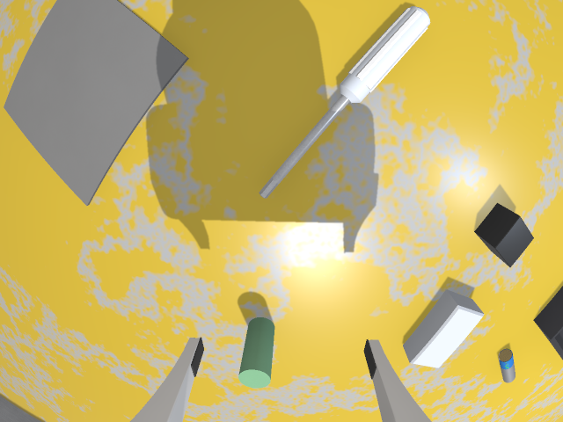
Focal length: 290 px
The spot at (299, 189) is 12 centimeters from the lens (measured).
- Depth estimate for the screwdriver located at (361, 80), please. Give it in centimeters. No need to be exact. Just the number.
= 9
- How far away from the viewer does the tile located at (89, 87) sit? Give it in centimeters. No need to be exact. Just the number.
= 10
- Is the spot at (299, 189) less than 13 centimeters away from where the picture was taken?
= Yes
